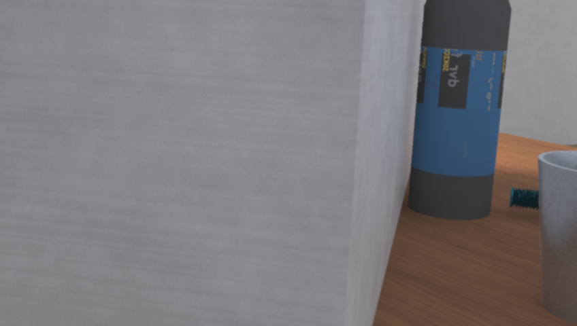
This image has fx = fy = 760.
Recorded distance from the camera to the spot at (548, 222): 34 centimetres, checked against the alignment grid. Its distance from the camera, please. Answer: 34 centimetres
